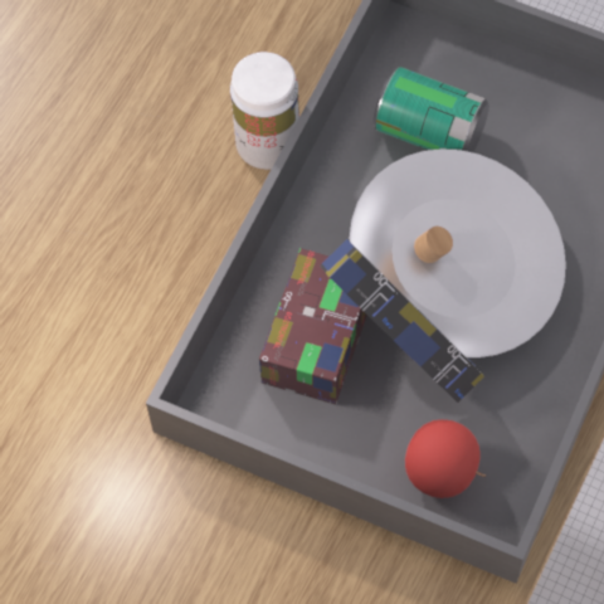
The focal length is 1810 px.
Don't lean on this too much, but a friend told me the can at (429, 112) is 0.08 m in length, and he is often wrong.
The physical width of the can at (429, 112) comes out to 0.07 m.
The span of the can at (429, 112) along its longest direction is 0.12 m.
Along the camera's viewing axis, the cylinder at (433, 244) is 1.86 m out.
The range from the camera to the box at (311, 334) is 1.83 m.
